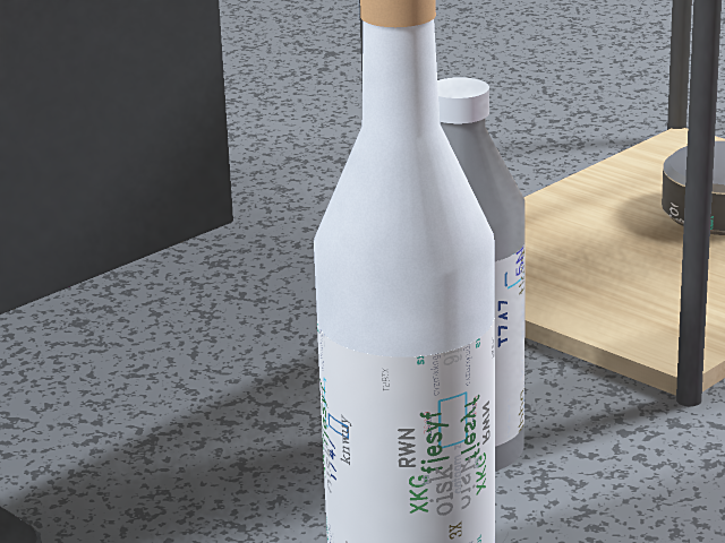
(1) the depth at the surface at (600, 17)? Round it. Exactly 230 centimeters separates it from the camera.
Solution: 230 centimeters, as you mentioned.
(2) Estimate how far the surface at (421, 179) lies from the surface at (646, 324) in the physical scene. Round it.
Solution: 52 centimeters
